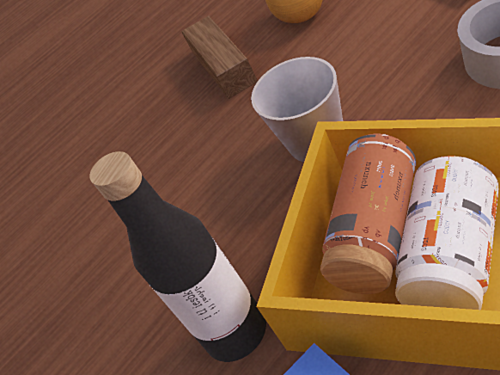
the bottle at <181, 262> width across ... 5.8 cm
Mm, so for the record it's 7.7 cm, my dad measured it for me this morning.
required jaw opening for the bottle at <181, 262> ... 7.7 cm
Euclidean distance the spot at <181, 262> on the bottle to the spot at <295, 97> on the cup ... 39.4 cm
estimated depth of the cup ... 106.2 cm
